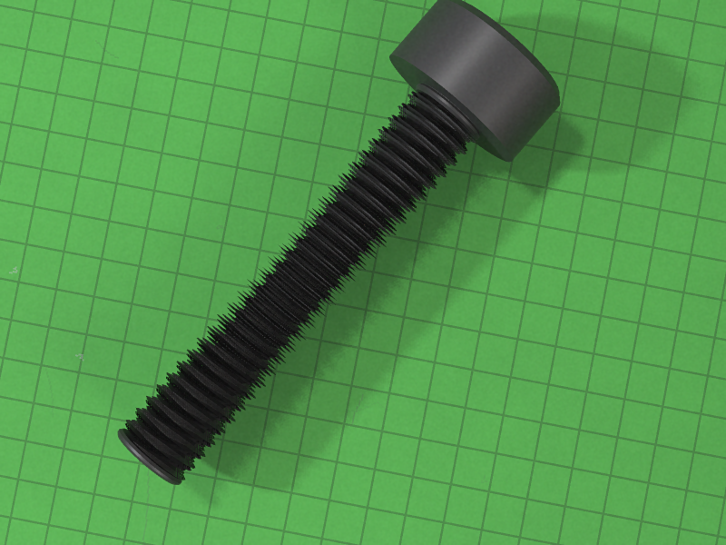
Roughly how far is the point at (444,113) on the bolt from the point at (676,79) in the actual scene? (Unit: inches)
2.6 inches
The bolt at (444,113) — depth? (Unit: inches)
14.1 inches
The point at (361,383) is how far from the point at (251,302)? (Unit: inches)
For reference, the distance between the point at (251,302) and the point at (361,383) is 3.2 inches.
3.2 inches
